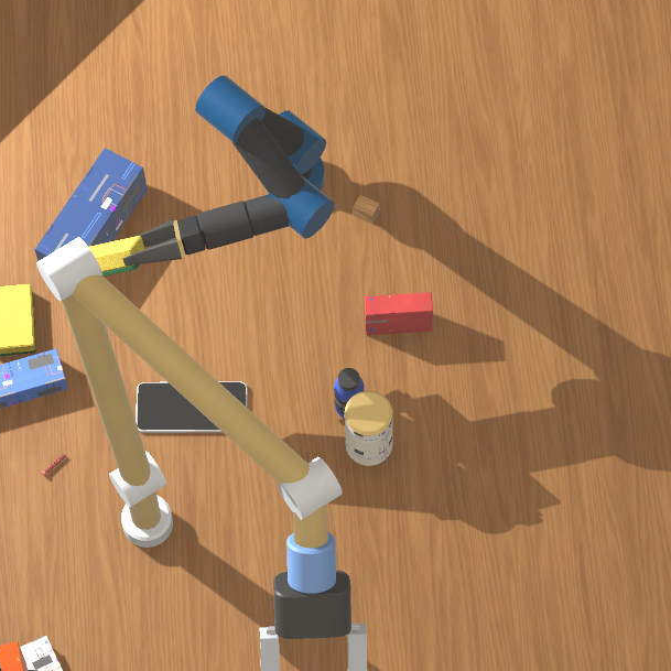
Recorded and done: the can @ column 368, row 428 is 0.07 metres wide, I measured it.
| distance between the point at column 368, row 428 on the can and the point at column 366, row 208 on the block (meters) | 0.44 |
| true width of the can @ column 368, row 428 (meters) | 0.07 |
